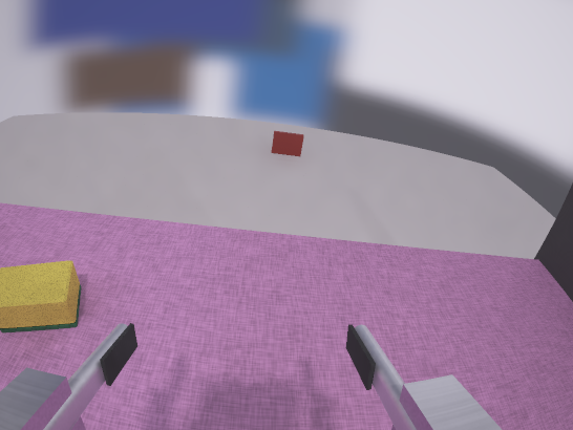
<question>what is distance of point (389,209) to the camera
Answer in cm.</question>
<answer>It's roughly 266.2 cm from the lens.</answer>
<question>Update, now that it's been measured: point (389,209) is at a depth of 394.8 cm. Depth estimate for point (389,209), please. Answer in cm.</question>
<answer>According to the information above, 394.8 cm.</answer>
